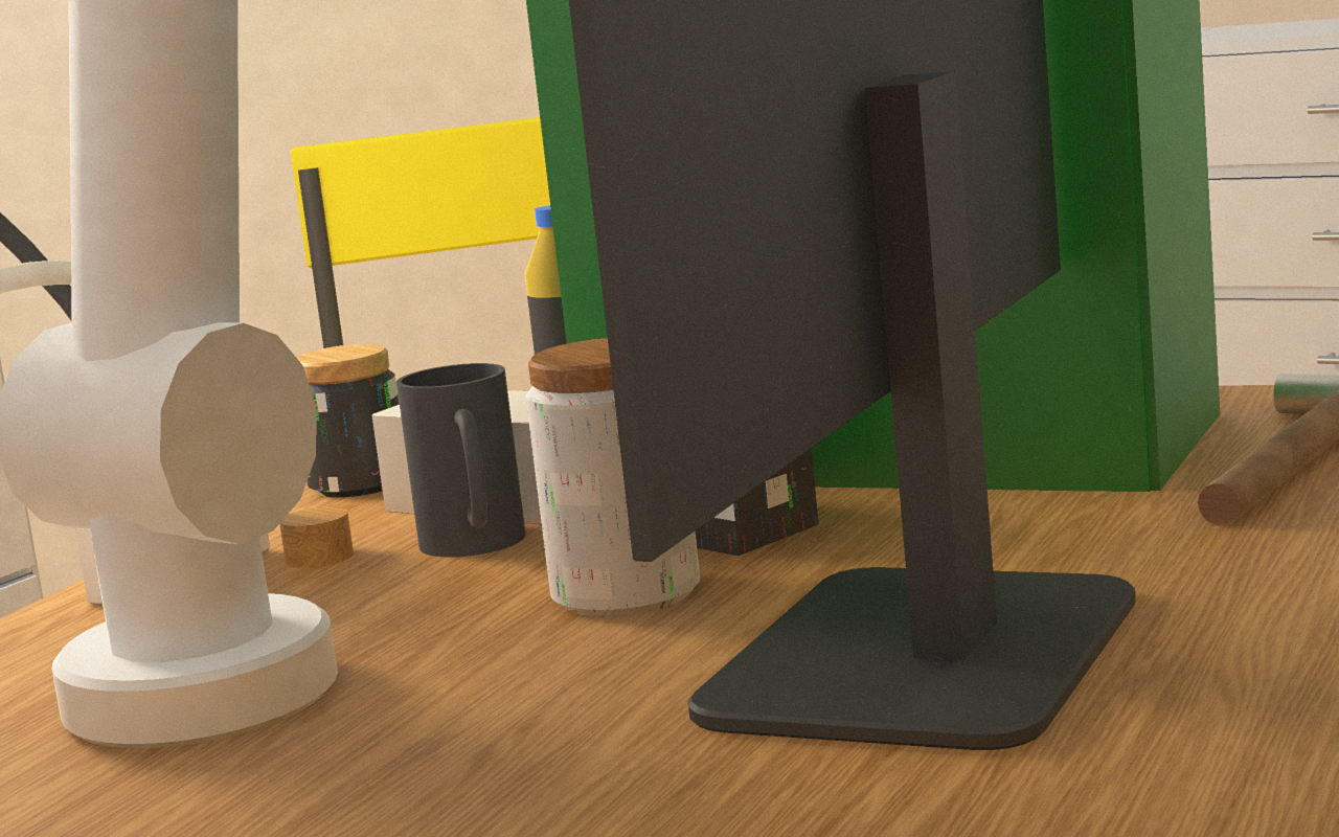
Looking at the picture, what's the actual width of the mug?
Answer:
6.6 cm
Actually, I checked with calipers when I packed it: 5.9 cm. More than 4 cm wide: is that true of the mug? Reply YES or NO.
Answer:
YES
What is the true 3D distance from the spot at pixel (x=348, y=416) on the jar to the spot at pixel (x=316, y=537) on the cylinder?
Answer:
15.1 cm
